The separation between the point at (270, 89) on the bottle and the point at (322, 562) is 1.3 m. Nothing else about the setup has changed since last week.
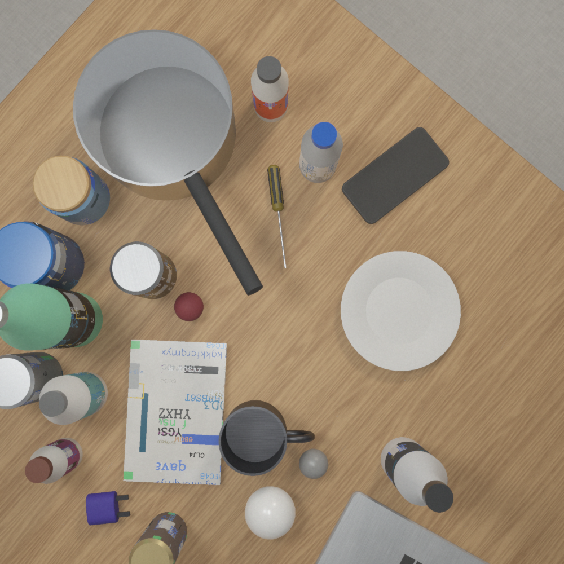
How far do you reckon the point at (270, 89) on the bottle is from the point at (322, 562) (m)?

The stated value is 1.3 m.

